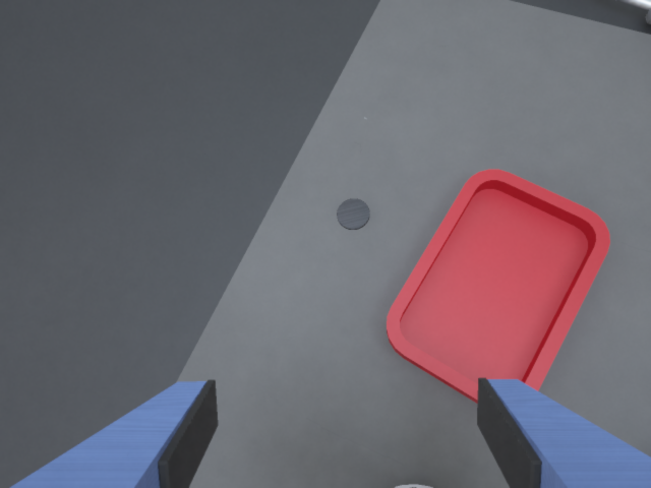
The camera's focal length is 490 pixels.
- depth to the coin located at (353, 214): 30 cm.
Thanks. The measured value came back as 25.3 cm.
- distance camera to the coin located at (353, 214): 25.3 cm.
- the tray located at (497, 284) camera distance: 23.1 cm.
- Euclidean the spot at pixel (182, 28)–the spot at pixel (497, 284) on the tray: 24.8 cm.
